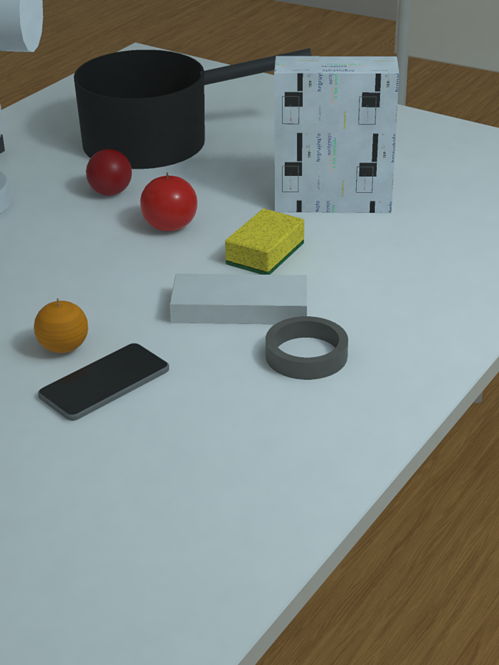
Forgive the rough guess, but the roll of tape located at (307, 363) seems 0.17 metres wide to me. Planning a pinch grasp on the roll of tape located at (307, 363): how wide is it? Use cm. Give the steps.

Depth: about 142.4 cm
Edge pixels: (266, 348), (347, 348)
Apparent span = 347 - 266 = 81 px
Focal length: about 1230 px
Actual span = depth * apparent span / focal length = 142.4 * 81 / 1230 = 9.4 cm
